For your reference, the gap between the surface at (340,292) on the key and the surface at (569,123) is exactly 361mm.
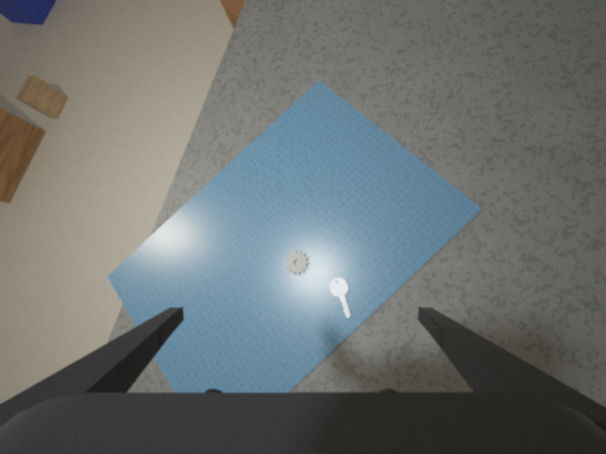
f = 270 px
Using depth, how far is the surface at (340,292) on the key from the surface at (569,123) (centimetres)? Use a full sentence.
A straight line from the surface at (340,292) on the key to the surface at (569,123) would be 36.1 cm long.
